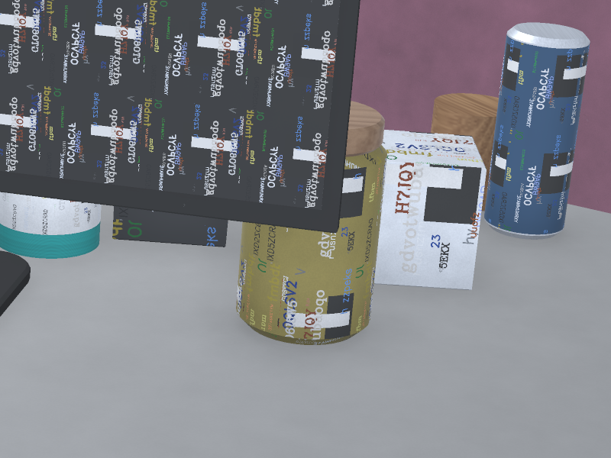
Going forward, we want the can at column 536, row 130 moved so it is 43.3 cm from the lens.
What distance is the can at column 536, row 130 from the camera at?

around 108.2 cm

